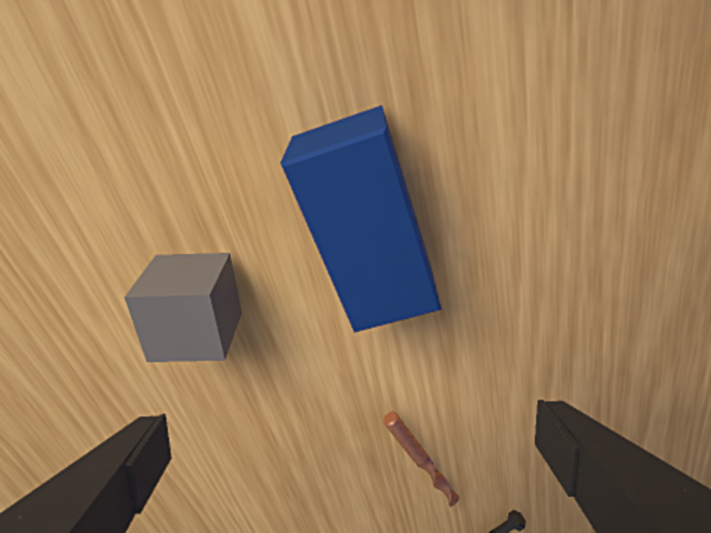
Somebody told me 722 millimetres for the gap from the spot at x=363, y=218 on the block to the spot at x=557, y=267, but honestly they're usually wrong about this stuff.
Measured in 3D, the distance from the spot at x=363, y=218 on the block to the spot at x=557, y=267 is 77 millimetres.
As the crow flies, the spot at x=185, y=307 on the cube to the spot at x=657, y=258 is 153 millimetres.
